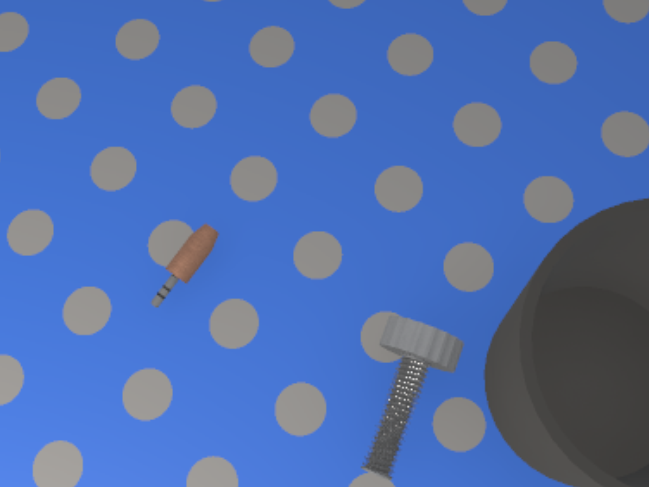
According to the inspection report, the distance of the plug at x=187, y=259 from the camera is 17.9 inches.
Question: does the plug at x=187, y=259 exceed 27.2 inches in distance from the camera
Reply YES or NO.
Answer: NO.

